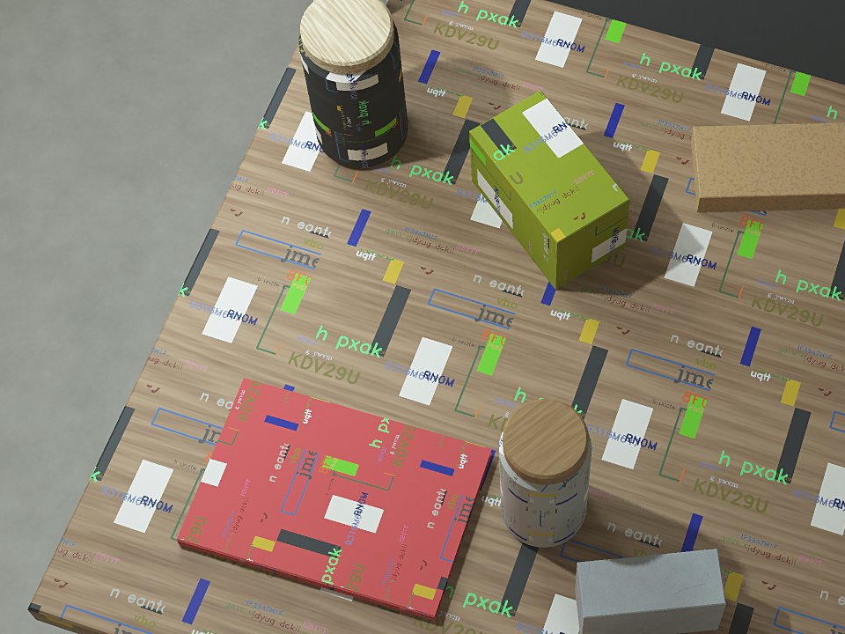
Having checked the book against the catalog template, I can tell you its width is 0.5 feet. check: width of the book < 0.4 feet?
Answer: no
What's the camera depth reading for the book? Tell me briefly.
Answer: 4.8 feet.
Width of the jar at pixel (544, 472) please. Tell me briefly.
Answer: 0.2 feet wide.
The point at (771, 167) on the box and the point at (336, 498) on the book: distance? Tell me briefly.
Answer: 1.6 feet
